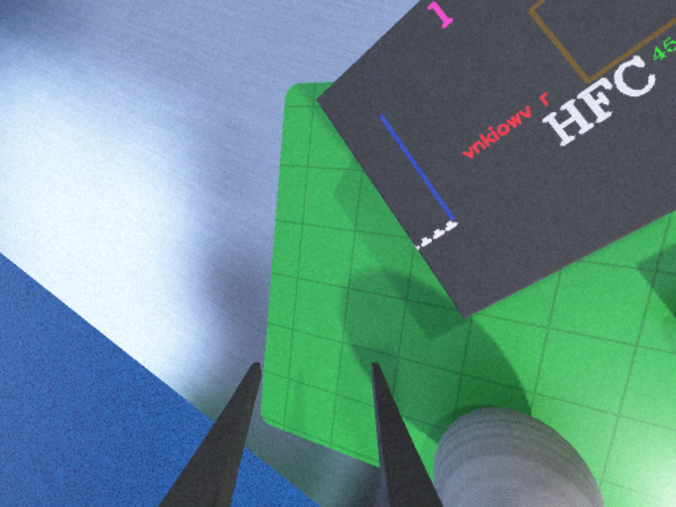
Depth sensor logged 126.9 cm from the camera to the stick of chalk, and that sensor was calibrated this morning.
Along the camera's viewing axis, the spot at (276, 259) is 21.1 cm out.
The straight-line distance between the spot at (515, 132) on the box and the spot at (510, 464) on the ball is 12.2 cm.
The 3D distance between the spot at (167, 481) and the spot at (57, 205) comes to 170.3 cm.
